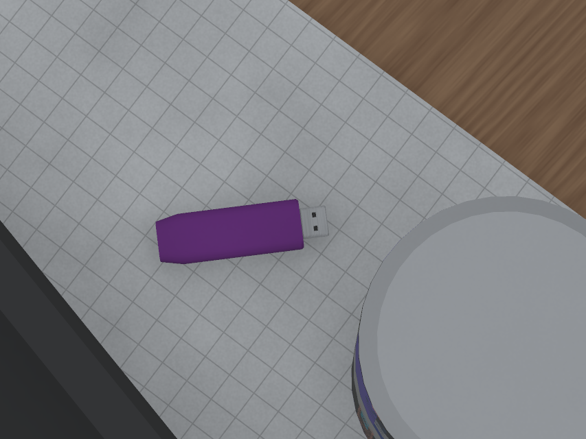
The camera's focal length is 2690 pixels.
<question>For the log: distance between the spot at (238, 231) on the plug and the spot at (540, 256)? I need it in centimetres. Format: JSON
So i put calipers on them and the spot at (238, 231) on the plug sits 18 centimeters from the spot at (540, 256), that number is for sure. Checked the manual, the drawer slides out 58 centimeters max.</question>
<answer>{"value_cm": 18}</answer>
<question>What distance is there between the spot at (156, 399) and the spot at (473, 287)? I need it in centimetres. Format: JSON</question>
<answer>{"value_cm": 19}</answer>
